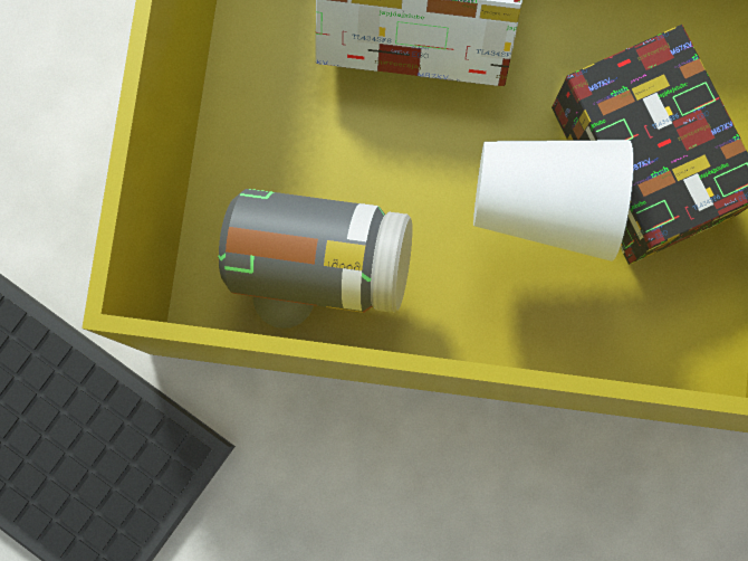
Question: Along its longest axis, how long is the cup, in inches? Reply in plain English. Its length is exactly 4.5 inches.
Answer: The overall length of the cup works out to 4.5 inches.

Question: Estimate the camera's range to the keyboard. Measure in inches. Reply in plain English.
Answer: The keyboard sits 39.1 inches from the camera.

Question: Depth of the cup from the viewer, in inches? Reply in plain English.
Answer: The distance between the lens and the cup is 33.9 inches.

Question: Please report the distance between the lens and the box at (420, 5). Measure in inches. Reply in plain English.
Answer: The box at (420, 5) is at a depth of 36.6 inches.

